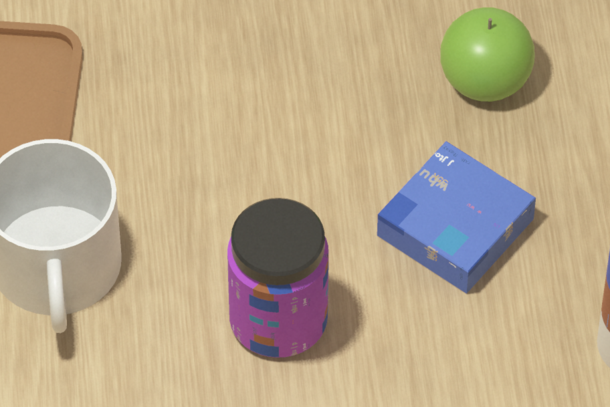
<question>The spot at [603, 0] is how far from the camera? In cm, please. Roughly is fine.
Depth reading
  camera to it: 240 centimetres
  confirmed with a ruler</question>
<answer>240 centimetres.</answer>
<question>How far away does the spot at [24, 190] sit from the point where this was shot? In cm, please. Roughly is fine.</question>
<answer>227 centimetres.</answer>
